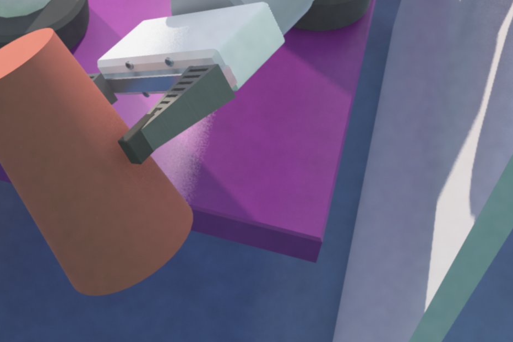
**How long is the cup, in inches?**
The span of the cup along its longest direction is 5 inches.

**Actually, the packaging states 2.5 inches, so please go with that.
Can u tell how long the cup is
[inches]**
Along its longest axis, the cup measures 2.5 inches.

